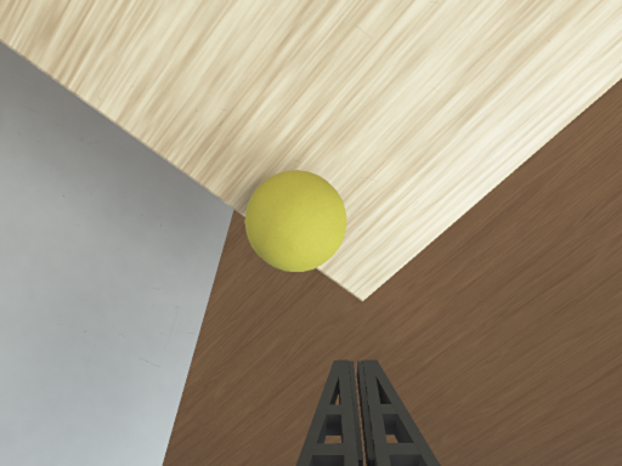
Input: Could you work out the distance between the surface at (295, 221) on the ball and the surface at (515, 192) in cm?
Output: Roughly 114.4 centimetres.
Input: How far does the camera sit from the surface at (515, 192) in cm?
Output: Its depth is about 118.5 centimetres.
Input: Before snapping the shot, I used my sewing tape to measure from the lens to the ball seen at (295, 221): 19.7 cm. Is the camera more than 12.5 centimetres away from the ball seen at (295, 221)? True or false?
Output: True
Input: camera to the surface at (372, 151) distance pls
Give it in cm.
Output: 23.2 centimetres from the camera.
